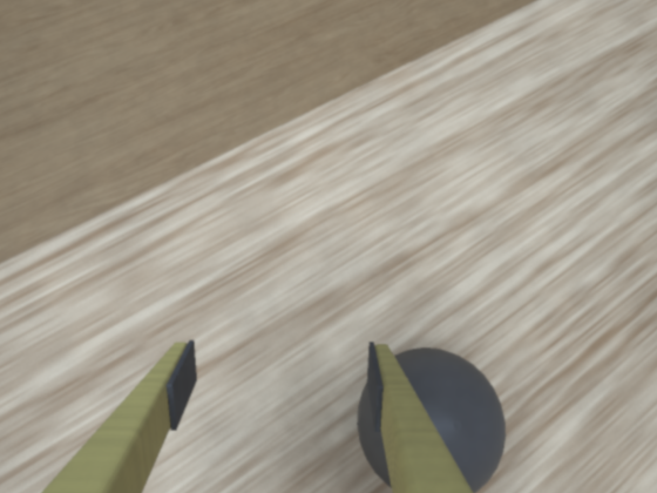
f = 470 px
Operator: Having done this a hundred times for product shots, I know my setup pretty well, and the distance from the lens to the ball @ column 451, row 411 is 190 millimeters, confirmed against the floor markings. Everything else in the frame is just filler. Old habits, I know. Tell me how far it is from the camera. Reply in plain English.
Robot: The distance between the lens and the ball @ column 451, row 411 is 190 millimeters.
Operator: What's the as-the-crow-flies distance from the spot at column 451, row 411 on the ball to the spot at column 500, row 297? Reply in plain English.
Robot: A straight line from the spot at column 451, row 411 on the ball to the spot at column 500, row 297 would be 110 millimeters long.
